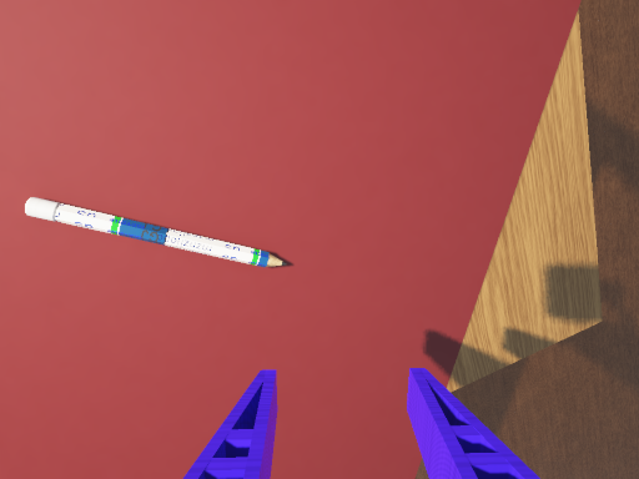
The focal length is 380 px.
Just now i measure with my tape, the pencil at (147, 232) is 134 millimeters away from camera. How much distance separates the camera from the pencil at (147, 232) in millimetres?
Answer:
134 millimeters
